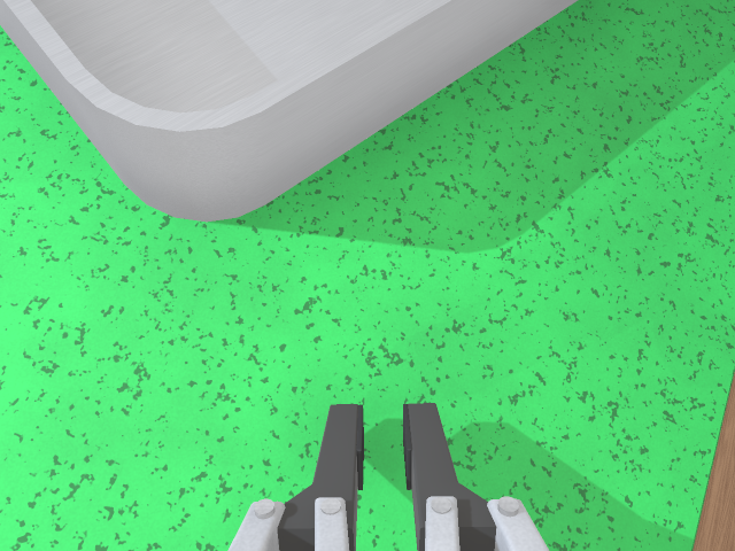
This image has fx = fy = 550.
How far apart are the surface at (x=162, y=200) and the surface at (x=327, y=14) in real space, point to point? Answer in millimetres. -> Around 106 millimeters, point to point.
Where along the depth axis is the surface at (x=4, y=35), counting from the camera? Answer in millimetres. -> I'd say 200 millimeters.
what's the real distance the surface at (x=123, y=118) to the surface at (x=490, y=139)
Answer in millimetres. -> It's about 139 millimeters.
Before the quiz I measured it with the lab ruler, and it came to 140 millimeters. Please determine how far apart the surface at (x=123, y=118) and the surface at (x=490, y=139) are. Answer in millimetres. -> It comes to 140 millimeters.
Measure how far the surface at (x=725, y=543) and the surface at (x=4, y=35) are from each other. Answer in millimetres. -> It comes to 1194 millimeters.
